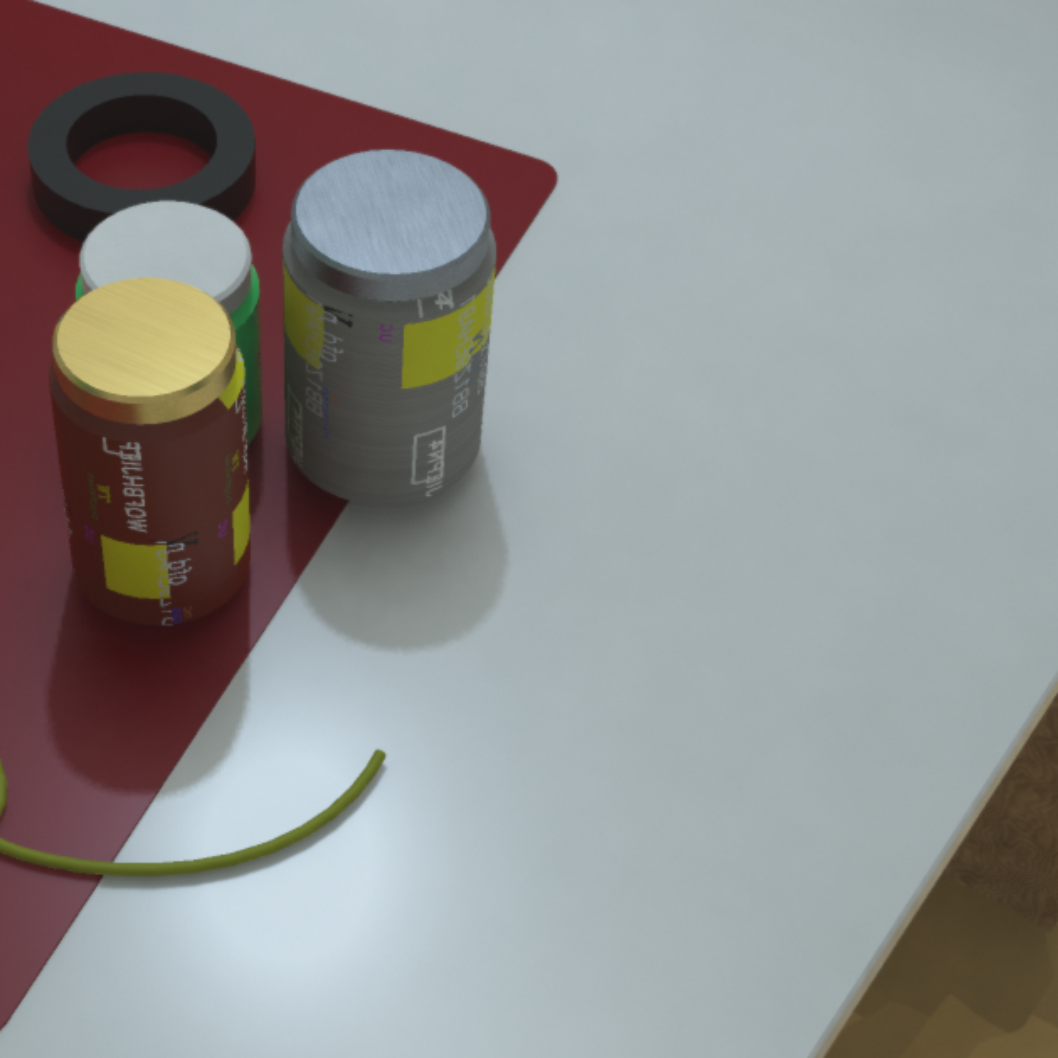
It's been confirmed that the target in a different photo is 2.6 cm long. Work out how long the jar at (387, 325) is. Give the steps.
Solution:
Distance ≈ 93.2 cm
Edge pixels: (389, 150), (389, 503)
Apparent size = 503 - 150 = 353 px
Focal length ≈ 2170 px
Real size = distance × apparent size / focal length = 93.2 × 353 / 2170 = 15.2 cm
